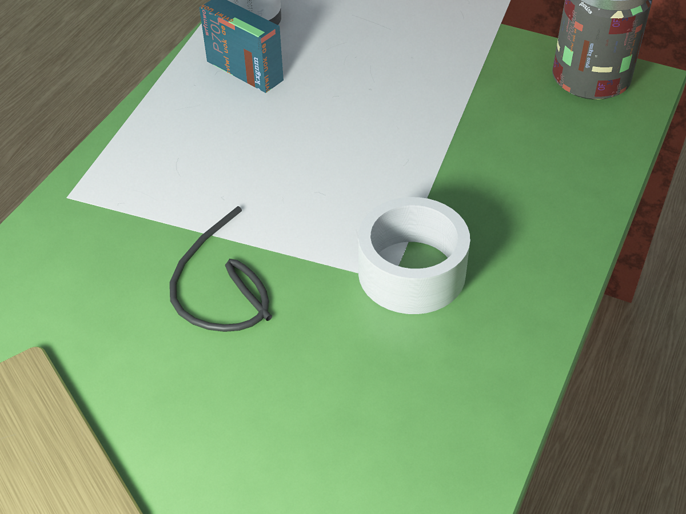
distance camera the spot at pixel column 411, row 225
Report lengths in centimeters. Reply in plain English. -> It's 89 cm away.
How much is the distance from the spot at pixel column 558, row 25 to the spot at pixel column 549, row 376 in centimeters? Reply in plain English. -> Somewhere around 85.4 cm.
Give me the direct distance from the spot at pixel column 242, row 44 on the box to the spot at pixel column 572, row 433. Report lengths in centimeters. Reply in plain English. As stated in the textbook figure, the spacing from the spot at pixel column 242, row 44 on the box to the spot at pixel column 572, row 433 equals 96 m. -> Roughly 96.2 cm. The 96 m figure must have the wrong number or unit.
